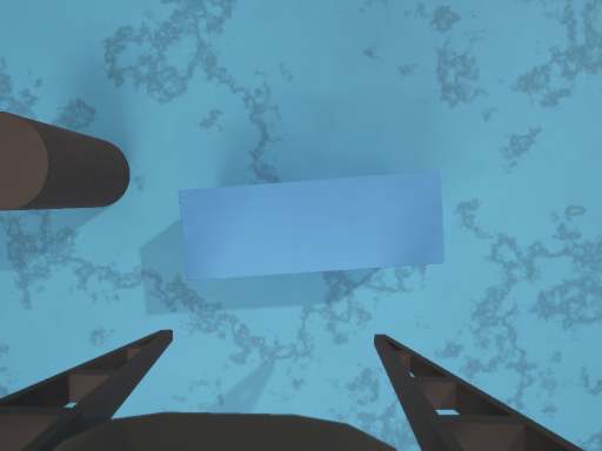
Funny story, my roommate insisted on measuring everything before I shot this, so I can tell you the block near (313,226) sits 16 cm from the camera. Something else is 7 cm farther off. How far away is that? 23 cm
